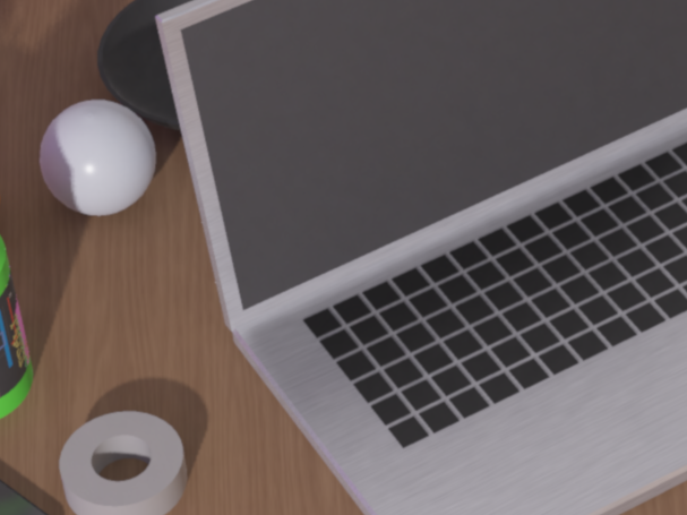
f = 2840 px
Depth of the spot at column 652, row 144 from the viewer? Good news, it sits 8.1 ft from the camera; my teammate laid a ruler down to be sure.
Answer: 8.1 ft
